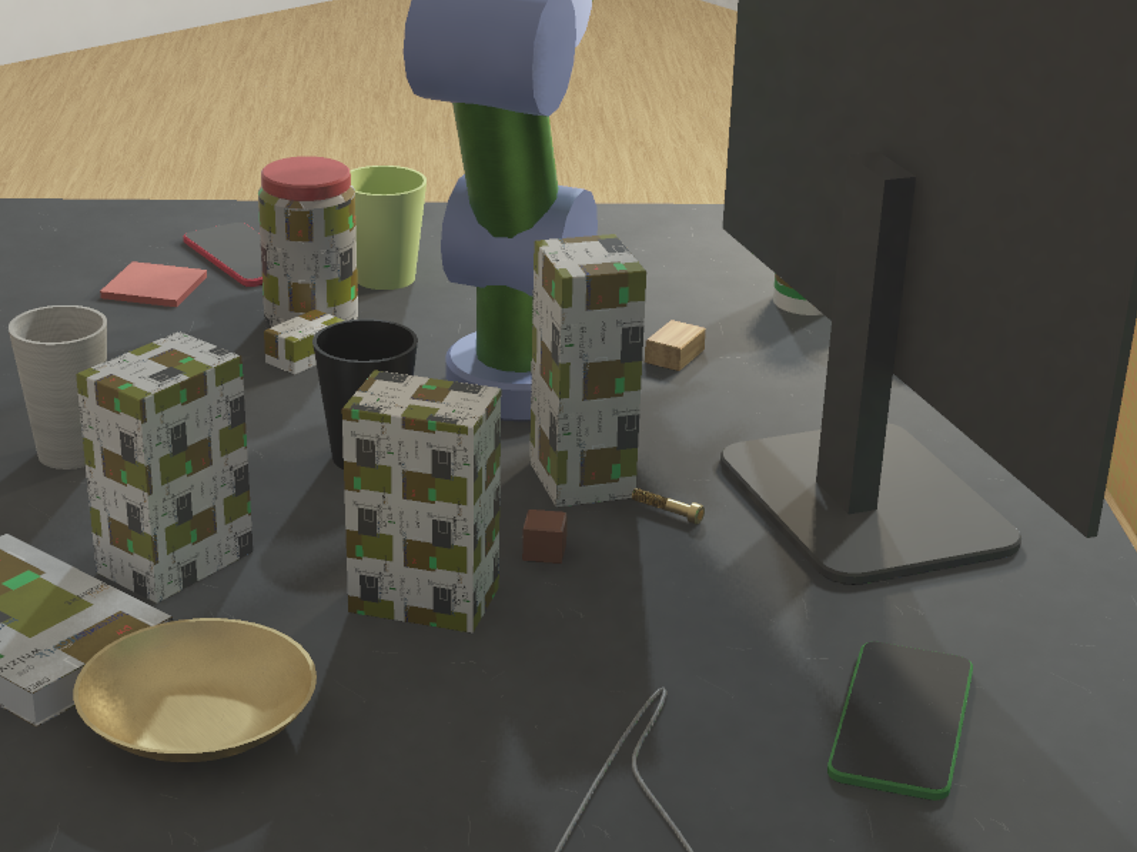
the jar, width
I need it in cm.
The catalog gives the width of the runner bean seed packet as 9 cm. Approximately 8 cm.
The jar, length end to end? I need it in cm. Looks like 14 cm.
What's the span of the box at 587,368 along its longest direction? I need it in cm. I make the box at 587,368 about 21 cm.
